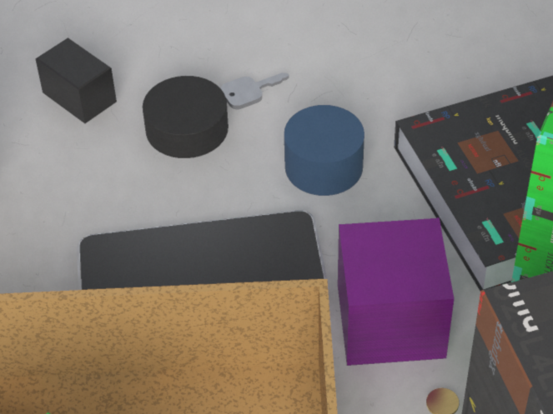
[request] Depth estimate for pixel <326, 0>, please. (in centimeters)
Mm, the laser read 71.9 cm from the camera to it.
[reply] According to the information above, 71.9 cm.
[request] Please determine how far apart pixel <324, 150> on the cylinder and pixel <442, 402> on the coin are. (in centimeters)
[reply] It comes to 13.4 cm.
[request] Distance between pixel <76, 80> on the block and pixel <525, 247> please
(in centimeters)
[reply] 26.7 cm
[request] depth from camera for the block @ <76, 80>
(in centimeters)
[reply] The depth is 64.6 cm.
